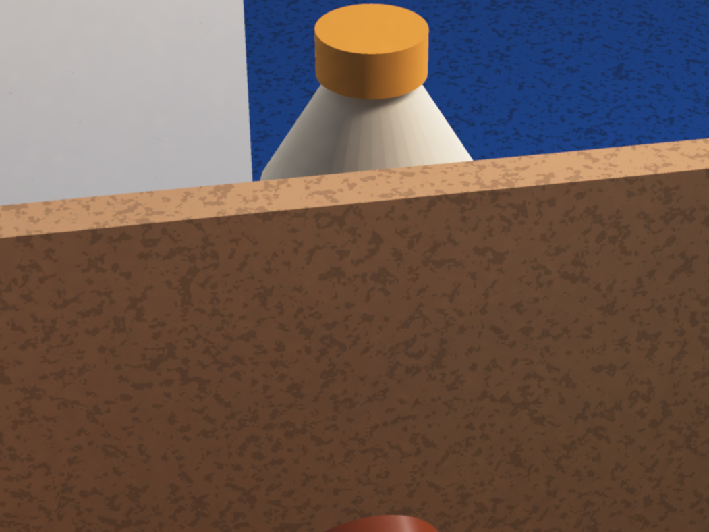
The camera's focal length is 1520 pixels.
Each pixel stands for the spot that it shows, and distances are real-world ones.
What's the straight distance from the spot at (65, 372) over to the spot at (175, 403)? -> About 24 millimetres.
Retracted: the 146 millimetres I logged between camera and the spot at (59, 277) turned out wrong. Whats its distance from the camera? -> About 301 millimetres.
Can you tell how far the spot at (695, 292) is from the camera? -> About 331 millimetres.
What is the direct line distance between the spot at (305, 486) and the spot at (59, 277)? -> About 79 millimetres.
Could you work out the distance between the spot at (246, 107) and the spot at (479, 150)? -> About 1457 millimetres.
